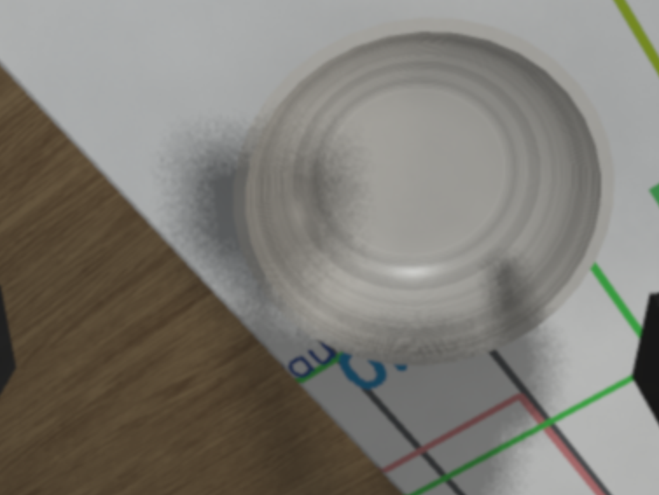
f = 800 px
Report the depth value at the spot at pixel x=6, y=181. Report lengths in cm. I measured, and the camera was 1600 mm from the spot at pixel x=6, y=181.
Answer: 160 cm
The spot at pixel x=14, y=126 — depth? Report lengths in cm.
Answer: 154.7 cm
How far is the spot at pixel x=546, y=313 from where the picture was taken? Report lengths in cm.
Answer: 27.3 cm
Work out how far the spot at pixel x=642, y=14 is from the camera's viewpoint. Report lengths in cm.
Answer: 26 cm
